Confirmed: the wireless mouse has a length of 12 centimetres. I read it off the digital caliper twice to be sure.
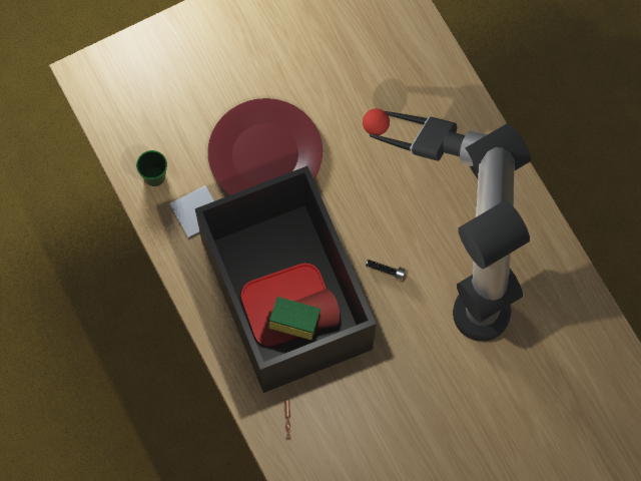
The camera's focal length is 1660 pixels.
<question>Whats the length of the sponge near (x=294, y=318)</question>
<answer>Approximately 10 centimetres.</answer>
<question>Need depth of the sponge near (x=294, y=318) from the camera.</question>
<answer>354 centimetres from the camera.</answer>
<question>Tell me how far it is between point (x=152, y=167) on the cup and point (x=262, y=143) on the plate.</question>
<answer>approx 26 centimetres</answer>
